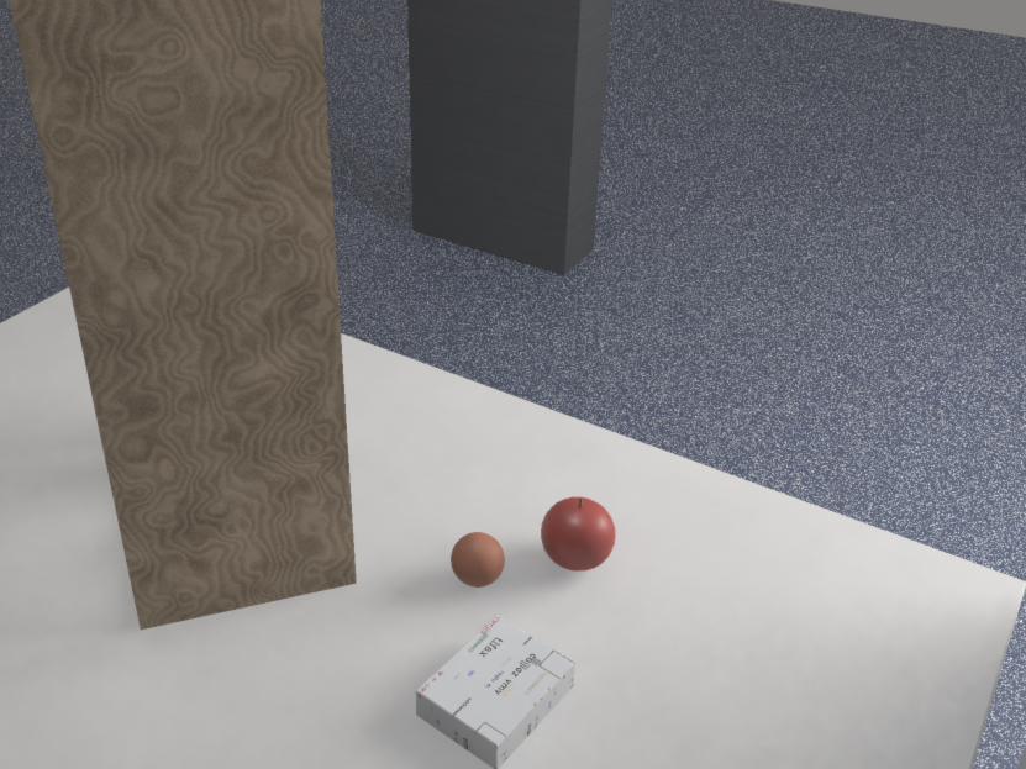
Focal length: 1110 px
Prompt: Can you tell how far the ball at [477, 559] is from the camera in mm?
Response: approx. 857 mm

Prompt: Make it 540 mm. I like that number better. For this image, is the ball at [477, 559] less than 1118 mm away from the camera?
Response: yes

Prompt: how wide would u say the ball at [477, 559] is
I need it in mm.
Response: approx. 41 mm

